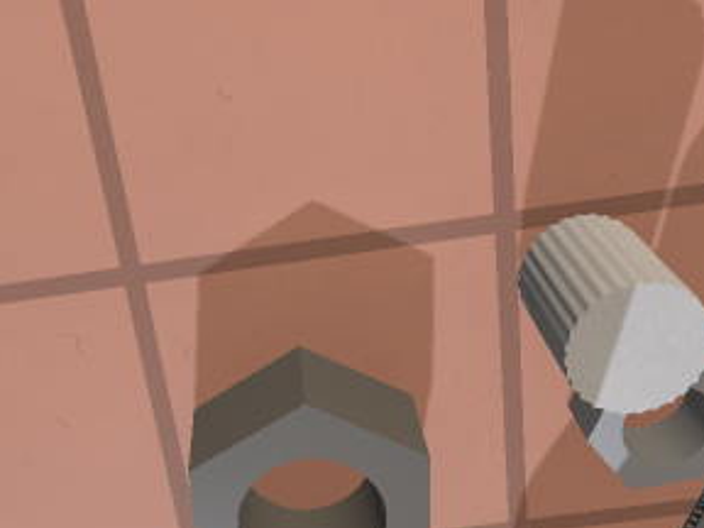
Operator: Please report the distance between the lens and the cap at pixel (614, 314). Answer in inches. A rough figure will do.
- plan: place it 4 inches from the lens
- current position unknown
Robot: 5 inches
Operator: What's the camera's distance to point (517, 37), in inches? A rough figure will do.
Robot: 5 inches
